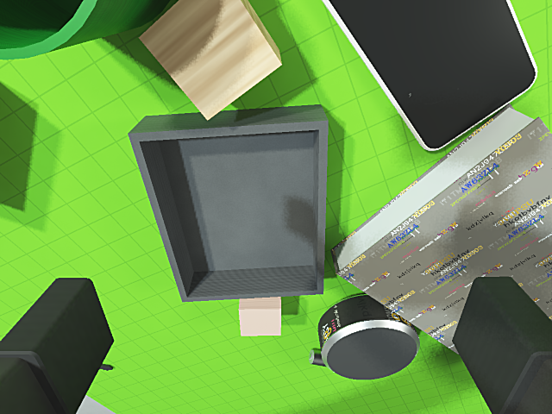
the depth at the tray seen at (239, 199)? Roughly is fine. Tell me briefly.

Somewhere near 23 cm.

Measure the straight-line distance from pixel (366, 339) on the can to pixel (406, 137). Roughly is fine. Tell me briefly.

roughly 16 cm

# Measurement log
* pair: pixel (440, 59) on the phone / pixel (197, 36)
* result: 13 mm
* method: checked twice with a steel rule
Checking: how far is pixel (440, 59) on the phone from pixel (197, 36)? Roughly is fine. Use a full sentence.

I think there's been a mix-up: it looks like 13 cm, not 13 mm.

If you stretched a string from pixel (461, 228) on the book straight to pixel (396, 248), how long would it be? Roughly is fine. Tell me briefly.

I get 4 cm.

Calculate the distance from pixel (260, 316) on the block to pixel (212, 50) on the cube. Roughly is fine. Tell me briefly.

The distance is about 19 cm.

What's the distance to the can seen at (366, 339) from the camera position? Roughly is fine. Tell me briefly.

About 27 cm from the camera.

